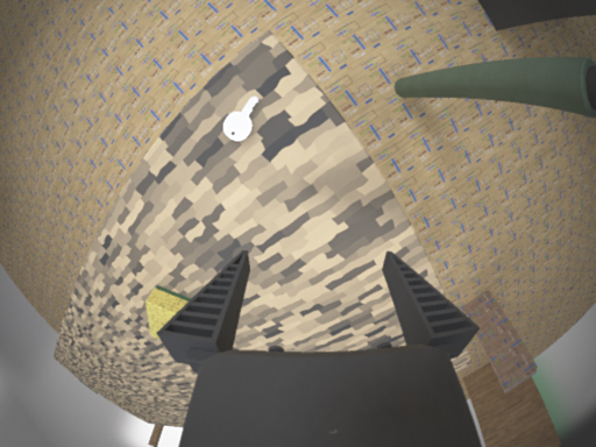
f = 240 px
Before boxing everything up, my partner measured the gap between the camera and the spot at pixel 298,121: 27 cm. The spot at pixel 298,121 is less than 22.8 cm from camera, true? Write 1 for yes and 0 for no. 0
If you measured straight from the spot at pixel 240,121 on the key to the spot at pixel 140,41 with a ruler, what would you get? 160.4 cm.
